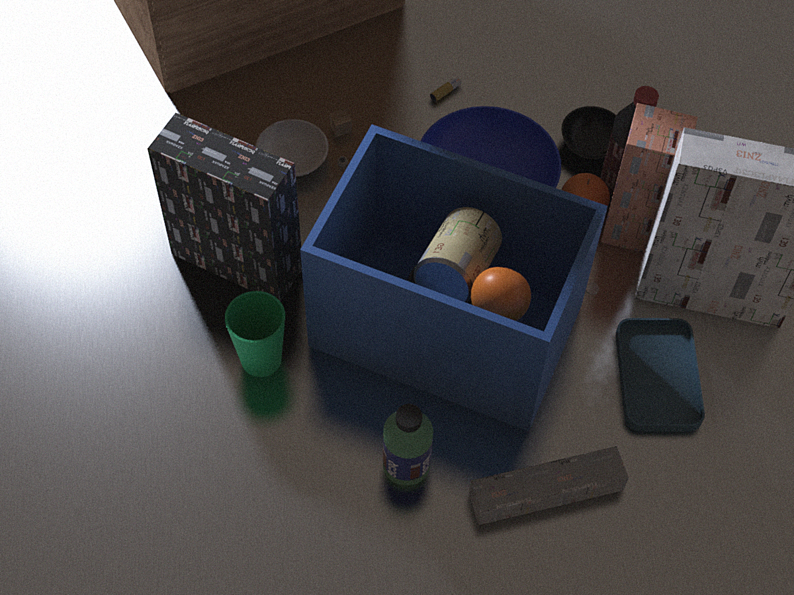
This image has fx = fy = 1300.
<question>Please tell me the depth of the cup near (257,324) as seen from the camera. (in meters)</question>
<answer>1.63</answer>
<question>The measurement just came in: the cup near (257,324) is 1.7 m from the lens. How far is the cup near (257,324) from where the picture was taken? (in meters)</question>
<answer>1.7</answer>
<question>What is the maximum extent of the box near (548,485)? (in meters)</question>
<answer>0.19</answer>
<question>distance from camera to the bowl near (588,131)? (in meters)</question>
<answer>1.93</answer>
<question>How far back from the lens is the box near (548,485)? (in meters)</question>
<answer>1.59</answer>
